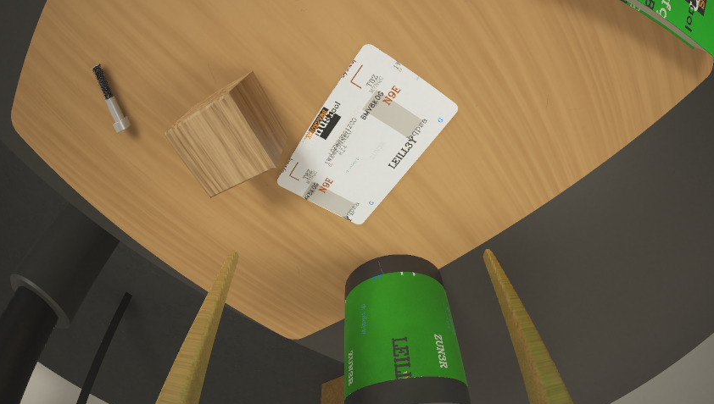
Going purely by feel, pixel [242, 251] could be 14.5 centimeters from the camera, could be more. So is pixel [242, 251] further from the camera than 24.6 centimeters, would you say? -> no
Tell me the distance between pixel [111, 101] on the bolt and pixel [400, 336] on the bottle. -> 19.2 centimeters
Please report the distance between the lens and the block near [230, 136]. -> 11.8 centimeters
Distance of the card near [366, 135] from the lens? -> 15.7 centimeters
